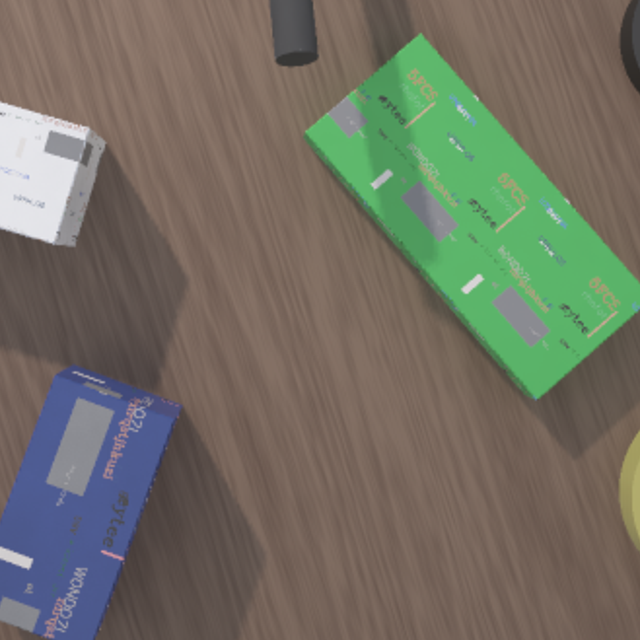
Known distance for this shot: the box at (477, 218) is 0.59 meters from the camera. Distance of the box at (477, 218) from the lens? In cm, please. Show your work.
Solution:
Distance = 59.0 cm, as given
There's nothing to calculate: the depth is 59.0 cm.
